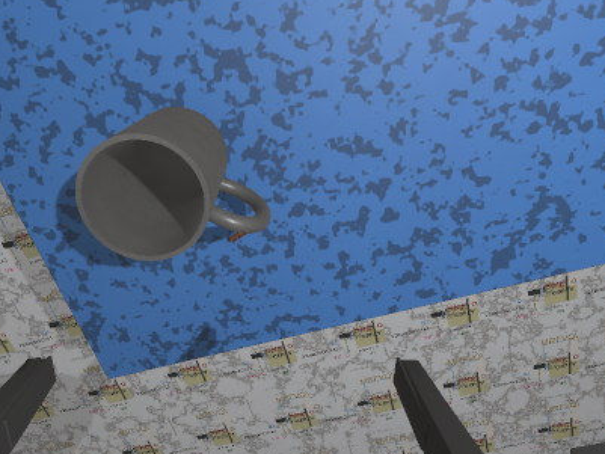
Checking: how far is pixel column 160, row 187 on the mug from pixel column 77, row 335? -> Approx. 39.8 in.
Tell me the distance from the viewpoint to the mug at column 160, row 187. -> Approx. 12.4 in.
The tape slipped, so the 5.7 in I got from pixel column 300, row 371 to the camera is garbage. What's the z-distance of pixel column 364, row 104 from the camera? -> Approx. 12.1 in.
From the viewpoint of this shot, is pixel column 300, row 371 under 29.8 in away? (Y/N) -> N.
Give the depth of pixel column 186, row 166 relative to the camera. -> Approx. 12.3 in.
